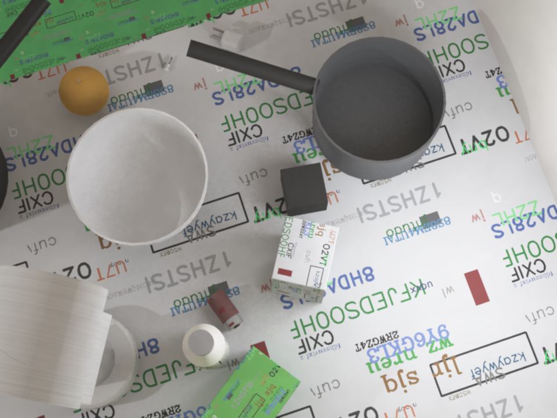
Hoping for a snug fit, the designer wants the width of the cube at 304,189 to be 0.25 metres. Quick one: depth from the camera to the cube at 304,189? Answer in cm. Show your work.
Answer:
Actual size ≈ 5.5 cm
Edge pixels: (283, 193), (324, 185)
Size in the image = sqrt((324 - 283)^2 + (193 - 185)^2) = 42 px
Focal length ≈ 940 px
Depth = focal length * actual size / size in the image = 940 * 5.5 / 42 = 123.1 cm
